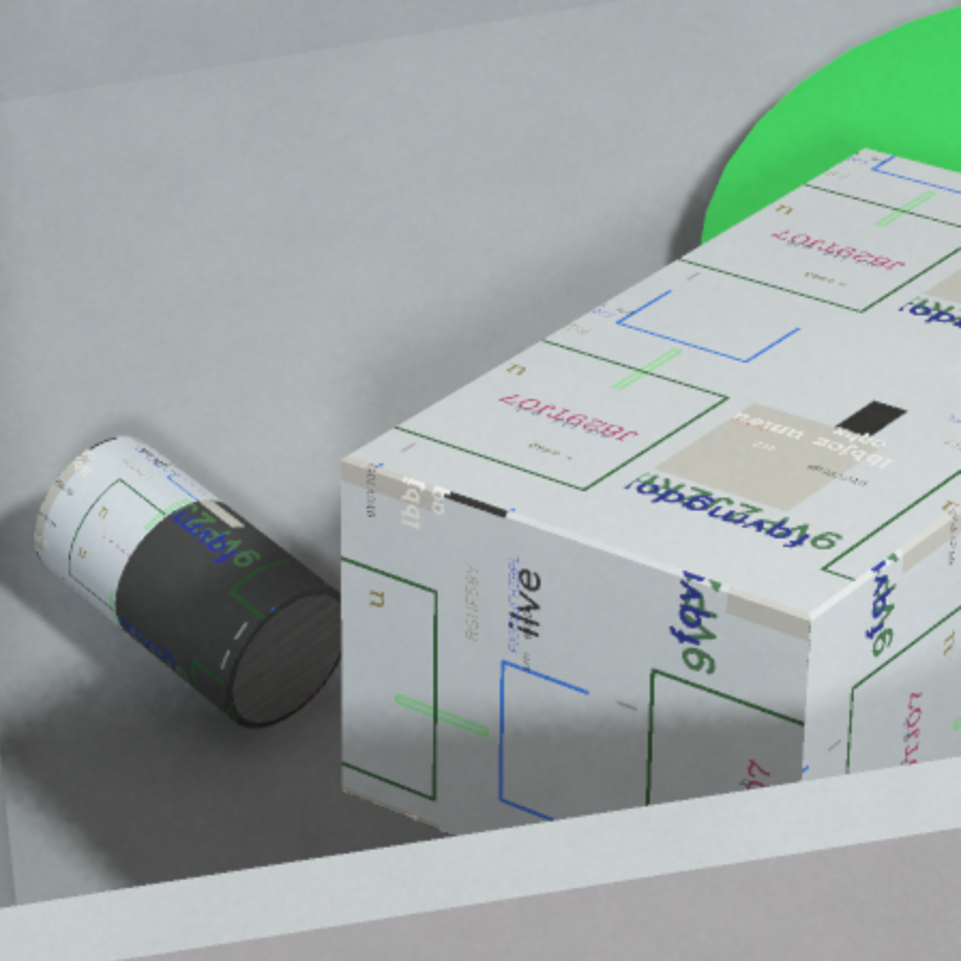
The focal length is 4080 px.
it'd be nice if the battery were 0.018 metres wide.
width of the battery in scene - 0.032 metres.
